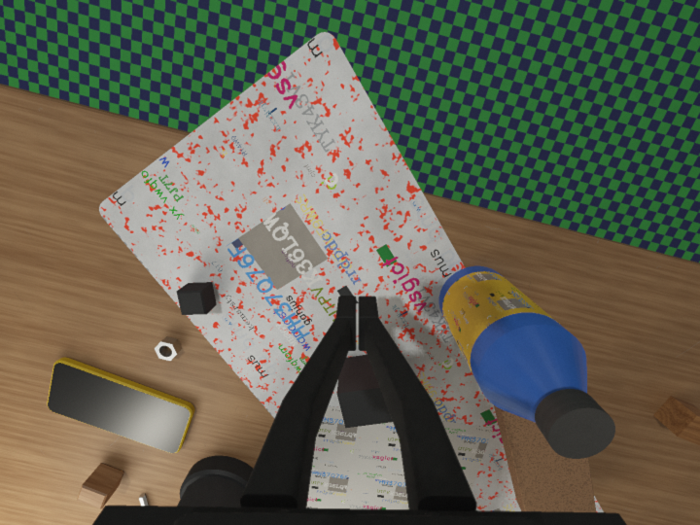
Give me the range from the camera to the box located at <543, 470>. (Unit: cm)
31.9
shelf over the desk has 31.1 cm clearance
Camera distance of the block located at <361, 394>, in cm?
27.4
